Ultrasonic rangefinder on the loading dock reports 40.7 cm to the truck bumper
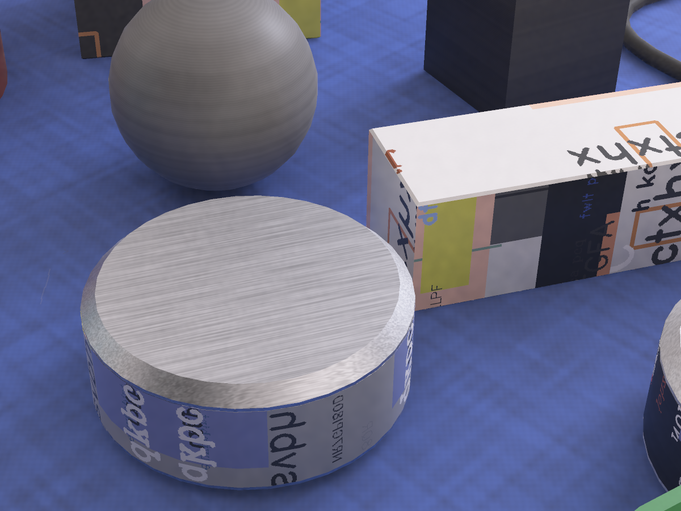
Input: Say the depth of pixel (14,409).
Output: 32.4 cm
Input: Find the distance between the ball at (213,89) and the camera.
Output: 36.3 cm
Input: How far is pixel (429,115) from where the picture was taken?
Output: 44.8 cm
